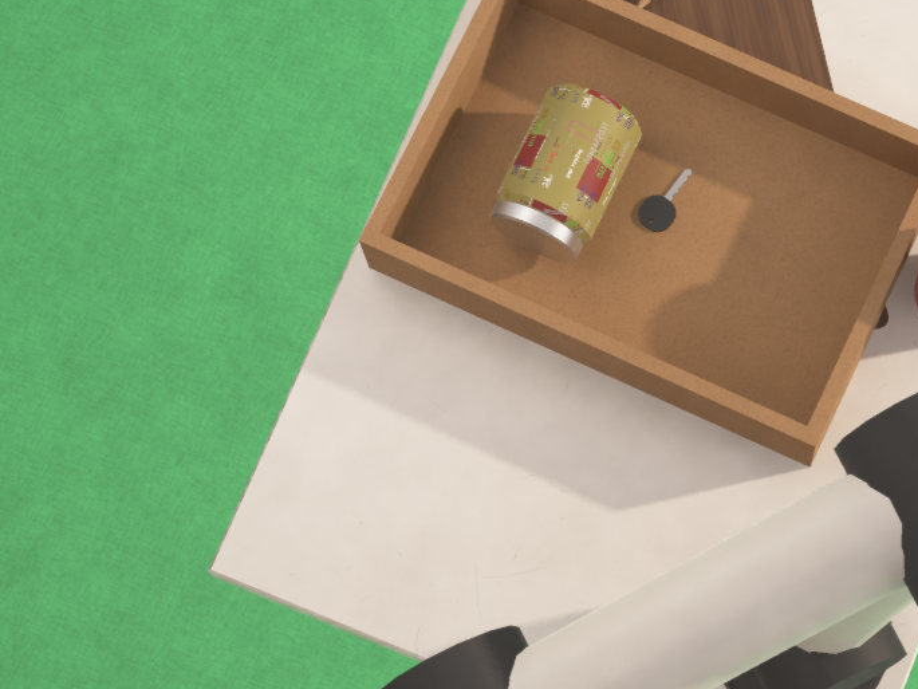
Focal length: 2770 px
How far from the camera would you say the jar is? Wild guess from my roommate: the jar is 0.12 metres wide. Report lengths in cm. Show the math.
True size ≈ 8.0 cm
Endpoints: (518, 148), (612, 195)
Size in the image = √((612 − 518)² + (195 − 148)²) = 105 px
Distance from the camera = focal length × true size / size in the image = 2770 × 8.0 / 105 = 211.0 cm
